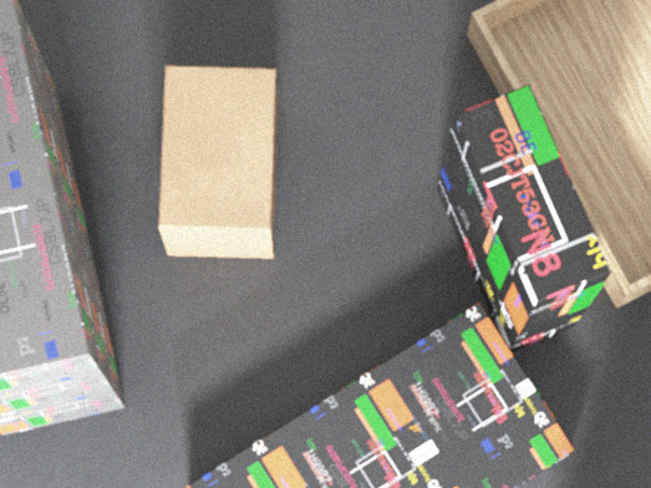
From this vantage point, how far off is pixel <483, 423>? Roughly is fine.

~1.3 m

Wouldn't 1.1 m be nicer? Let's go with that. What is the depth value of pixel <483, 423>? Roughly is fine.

~1.3 m

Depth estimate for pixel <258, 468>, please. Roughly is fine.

~1.3 m

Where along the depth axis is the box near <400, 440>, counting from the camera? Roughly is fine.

~1.3 m

